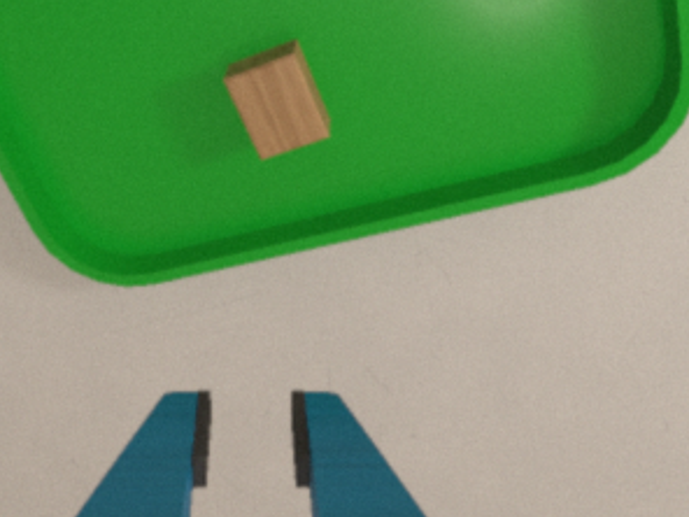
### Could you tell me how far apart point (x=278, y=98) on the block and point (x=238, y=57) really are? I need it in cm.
I get 2.5 centimeters.

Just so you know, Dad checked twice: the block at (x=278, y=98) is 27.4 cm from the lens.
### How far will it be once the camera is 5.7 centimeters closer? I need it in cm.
That would be 21.7 centimeters.

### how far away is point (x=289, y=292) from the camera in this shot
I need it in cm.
The depth is 35.1 centimeters.

